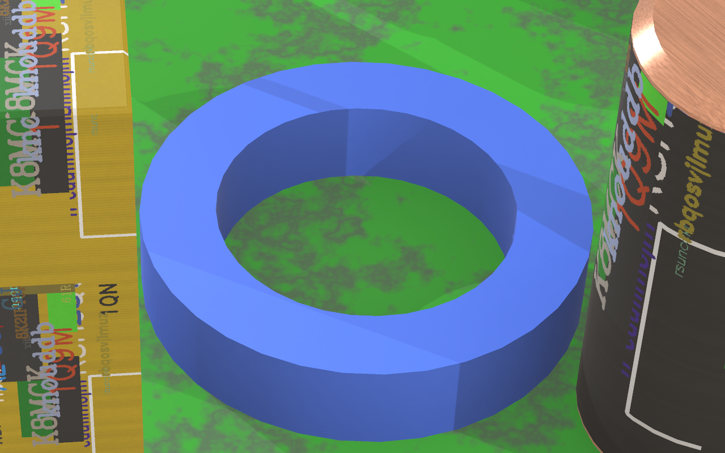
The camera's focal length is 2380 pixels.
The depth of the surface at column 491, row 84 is 67.4 centimeters.
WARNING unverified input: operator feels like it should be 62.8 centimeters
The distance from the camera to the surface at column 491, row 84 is 67.4 centimeters.
